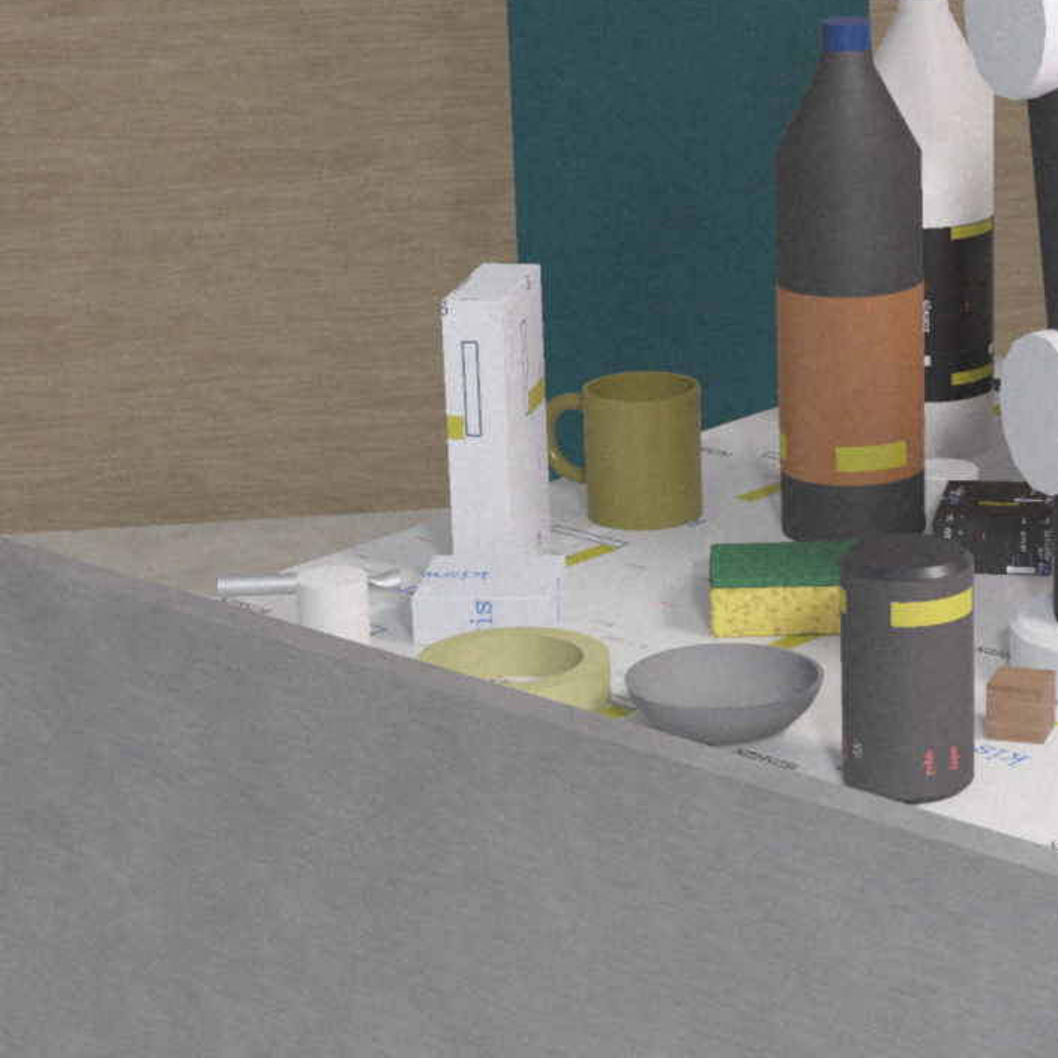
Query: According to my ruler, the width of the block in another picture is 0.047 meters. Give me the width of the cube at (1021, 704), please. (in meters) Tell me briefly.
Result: Somewhere near 0.03 meters.
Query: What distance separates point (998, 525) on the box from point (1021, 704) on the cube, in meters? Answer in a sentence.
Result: It's about 0.28 meters.
